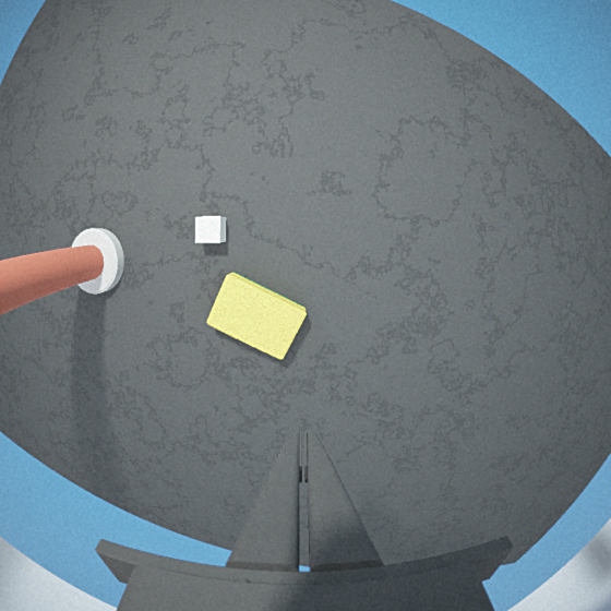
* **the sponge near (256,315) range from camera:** 35.6 centimeters
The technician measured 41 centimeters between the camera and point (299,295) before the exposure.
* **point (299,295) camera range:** 41 centimeters
